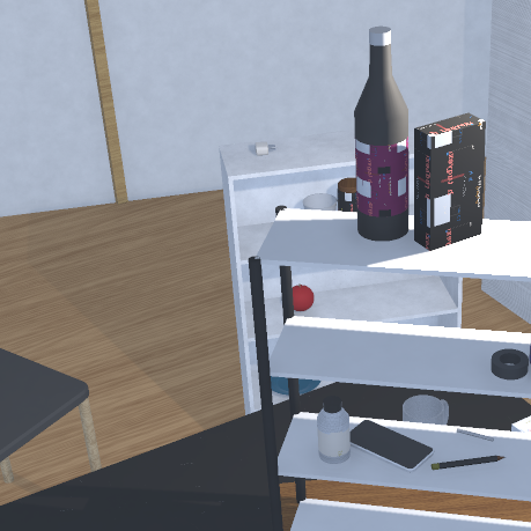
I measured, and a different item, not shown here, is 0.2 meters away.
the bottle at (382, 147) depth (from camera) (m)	1.6
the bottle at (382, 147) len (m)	0.3
